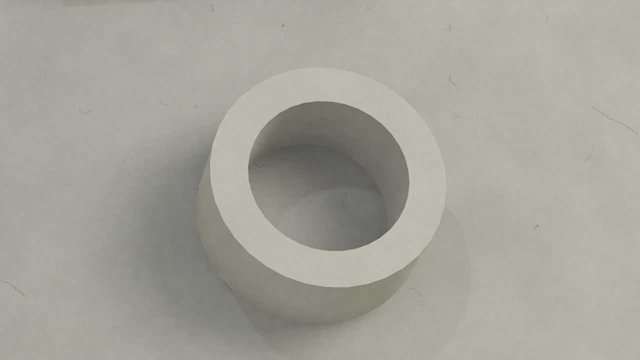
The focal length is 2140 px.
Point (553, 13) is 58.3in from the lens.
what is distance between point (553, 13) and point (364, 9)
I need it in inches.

I get 5.3in.

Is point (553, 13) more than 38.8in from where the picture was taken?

yes

